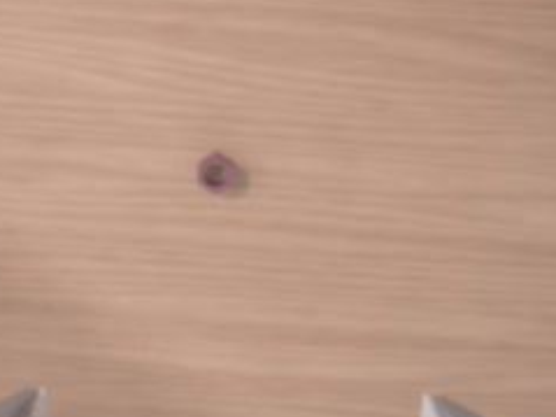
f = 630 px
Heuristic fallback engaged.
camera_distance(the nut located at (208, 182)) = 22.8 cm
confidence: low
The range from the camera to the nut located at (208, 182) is 29.1 cm.
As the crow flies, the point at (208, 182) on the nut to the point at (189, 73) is 5 cm.
